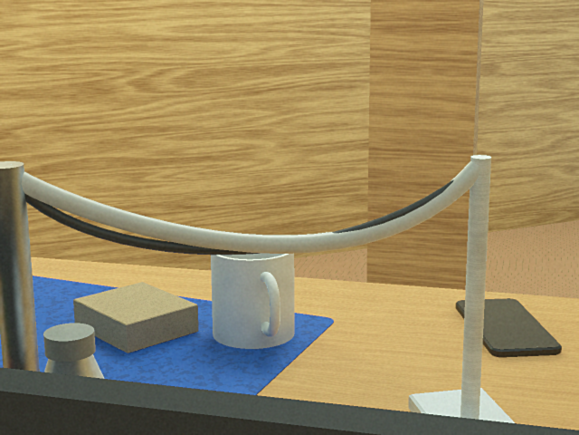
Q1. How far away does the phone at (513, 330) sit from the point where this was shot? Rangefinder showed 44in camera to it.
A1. 44in, going by the figure you gave.

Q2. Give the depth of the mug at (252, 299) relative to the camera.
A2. It's 42in away.

